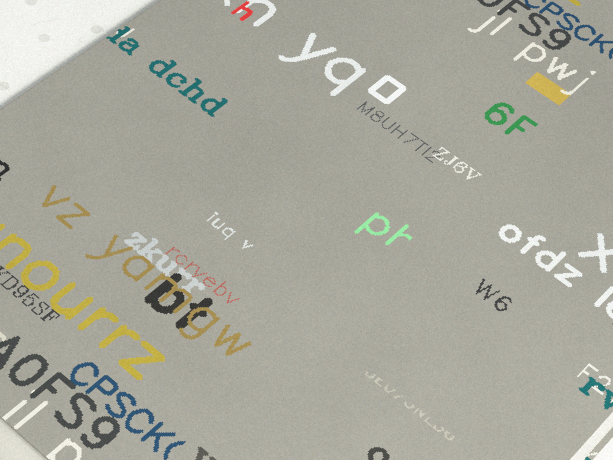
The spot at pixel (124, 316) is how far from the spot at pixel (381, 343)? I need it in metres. 0.058 meters
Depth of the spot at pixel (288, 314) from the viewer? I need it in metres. 0.361 meters
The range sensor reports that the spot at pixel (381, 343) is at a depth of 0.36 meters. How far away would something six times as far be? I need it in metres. 2.16 meters
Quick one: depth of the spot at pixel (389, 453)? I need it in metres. 0.342 meters
